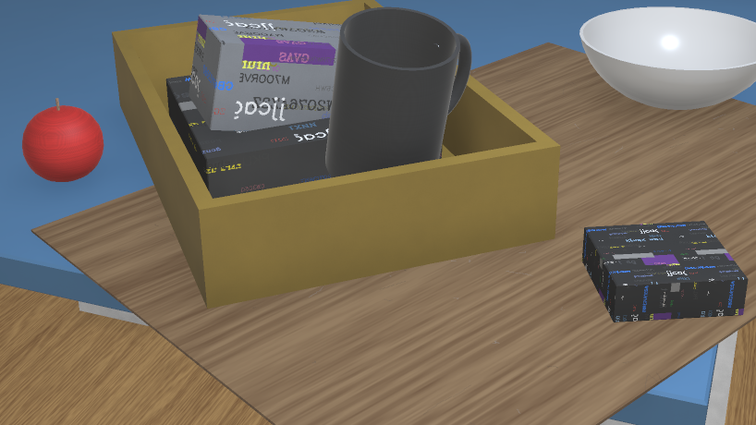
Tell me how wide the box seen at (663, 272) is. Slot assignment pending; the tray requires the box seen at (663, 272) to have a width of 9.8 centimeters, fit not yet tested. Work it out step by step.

Distance from the camera ≈ 73.7 cm
Opposite edges: (589, 275), (738, 267)
Span in the image = √((738 − 589)² + (275 − 267)²) = 149 px
Focal length ≈ 1120 px
Physical span = distance from the camera × span in the image / focal length = 73.7 × 149 / 1120 = 9.8 cm
